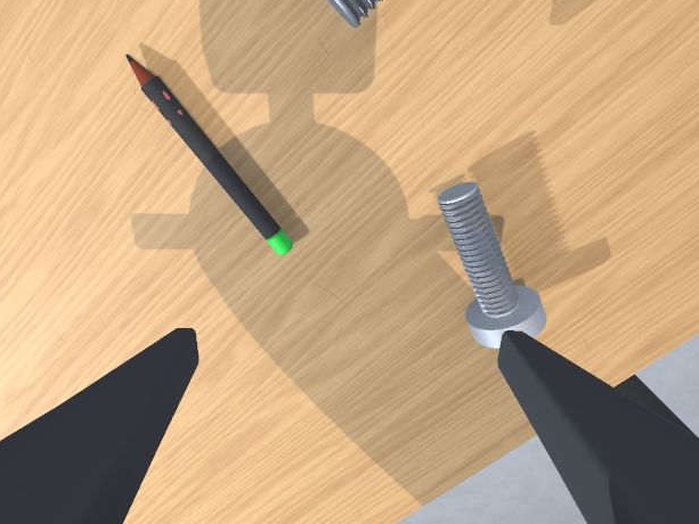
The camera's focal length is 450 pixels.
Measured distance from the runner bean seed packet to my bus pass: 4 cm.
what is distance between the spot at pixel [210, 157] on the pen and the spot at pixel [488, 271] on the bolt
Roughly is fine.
12 cm
